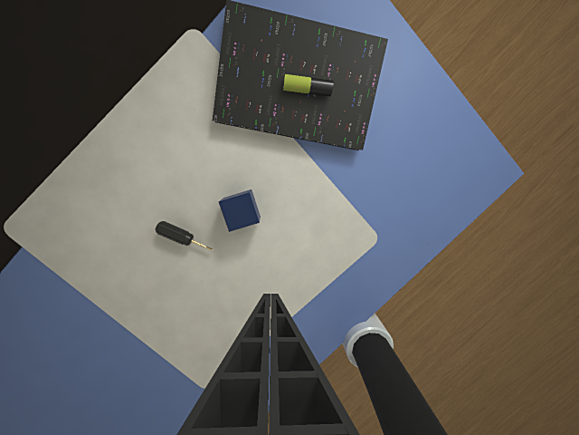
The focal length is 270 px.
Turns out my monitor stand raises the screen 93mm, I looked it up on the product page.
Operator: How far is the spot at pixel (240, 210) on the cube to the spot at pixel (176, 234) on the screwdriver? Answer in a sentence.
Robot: Measured in 3D, the distance from the spot at pixel (240, 210) on the cube to the spot at pixel (176, 234) on the screwdriver is 116mm.
